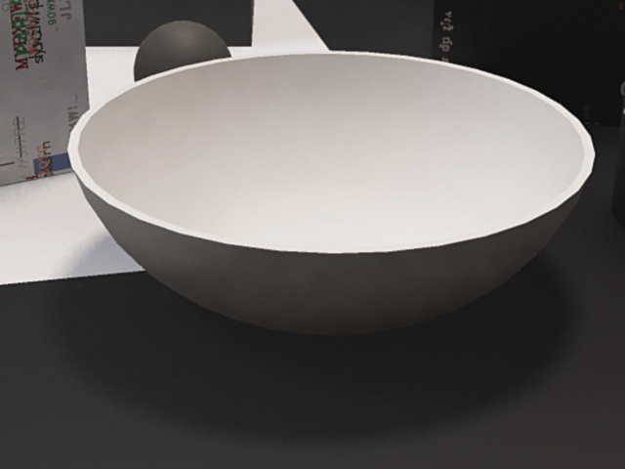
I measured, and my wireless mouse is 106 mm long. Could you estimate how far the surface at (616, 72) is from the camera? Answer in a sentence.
The range from the camera to the surface at (616, 72) is 563 mm.
